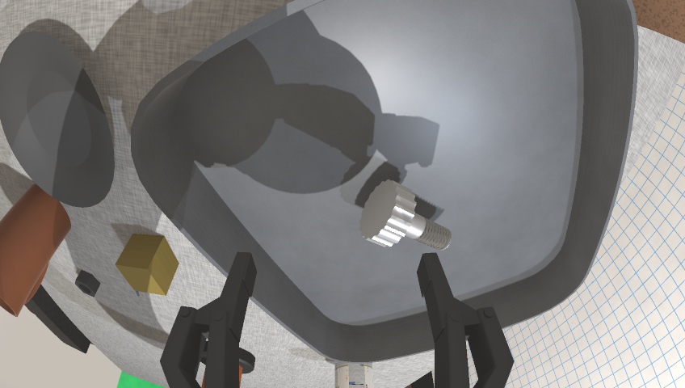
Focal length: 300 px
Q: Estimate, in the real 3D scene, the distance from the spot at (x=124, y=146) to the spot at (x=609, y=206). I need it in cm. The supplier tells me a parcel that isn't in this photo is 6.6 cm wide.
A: Around 34 cm.
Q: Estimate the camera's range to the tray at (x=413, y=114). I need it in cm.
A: Around 15.6 cm.
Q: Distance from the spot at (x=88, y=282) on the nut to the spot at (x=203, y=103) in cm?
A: Around 30.5 cm.
